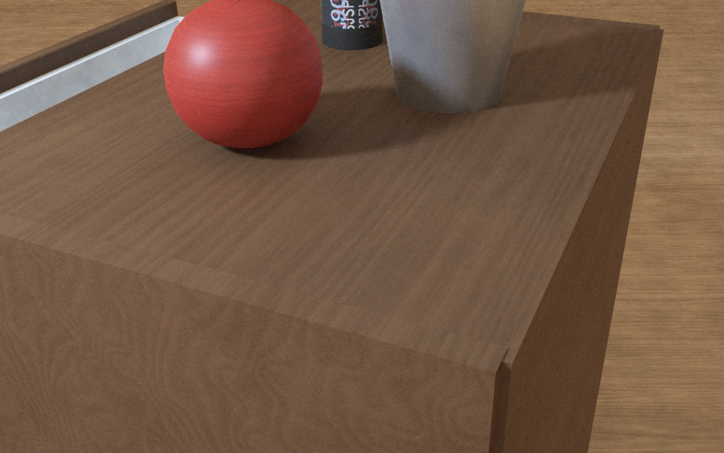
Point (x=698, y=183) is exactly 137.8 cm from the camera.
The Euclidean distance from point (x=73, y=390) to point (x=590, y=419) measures 49.2 cm.
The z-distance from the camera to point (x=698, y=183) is 137.8 cm.
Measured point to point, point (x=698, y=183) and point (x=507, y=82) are 102.8 cm apart.
